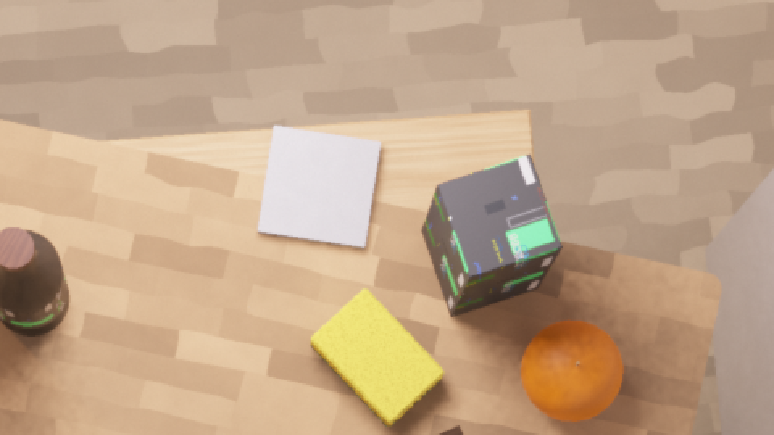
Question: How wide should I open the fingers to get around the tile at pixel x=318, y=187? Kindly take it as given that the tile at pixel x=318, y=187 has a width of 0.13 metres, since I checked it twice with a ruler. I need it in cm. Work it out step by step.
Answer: Physical size = 13.0 cm, as given
There's nothing to calculate: the width is 13.0 cm.
